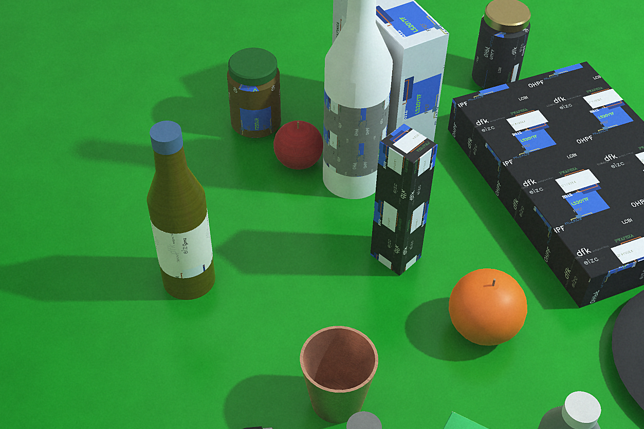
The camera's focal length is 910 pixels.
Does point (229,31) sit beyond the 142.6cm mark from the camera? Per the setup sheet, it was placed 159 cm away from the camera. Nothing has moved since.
yes

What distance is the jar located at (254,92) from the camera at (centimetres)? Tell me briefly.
Depth: 133.1cm.

